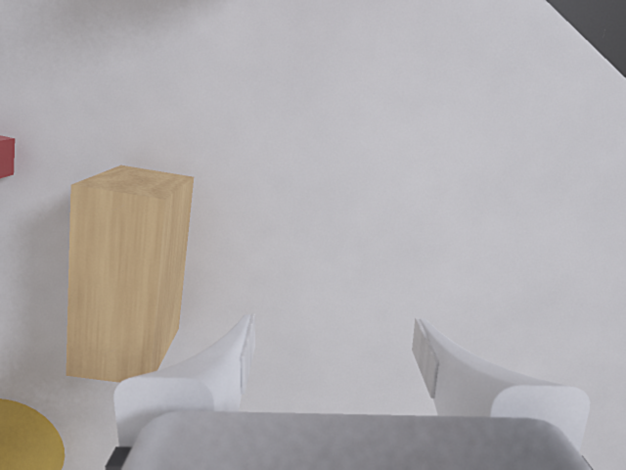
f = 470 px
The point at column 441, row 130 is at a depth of 30 cm.
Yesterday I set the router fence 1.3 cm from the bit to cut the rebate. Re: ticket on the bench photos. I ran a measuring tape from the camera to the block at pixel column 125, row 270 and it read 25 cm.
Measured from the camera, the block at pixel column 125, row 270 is 25 cm away.
